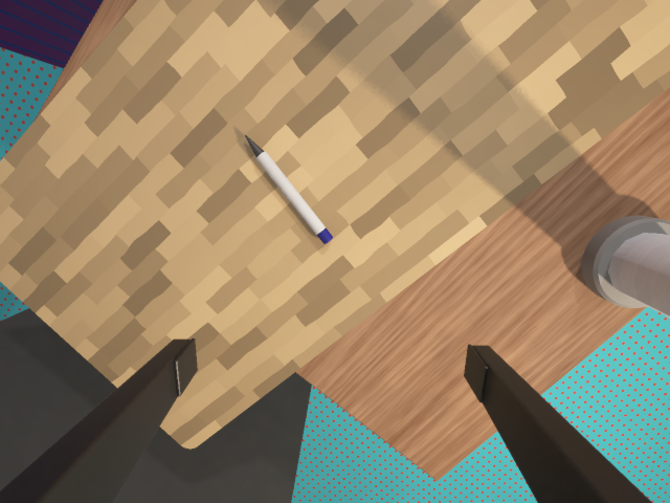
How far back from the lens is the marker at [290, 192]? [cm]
about 33.6 centimeters

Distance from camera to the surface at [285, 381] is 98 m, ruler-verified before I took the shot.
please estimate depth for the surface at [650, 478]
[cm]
about 127.9 centimeters

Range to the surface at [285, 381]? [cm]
Roughly 98.1 centimeters. The 98 m figure must have the wrong number or unit.

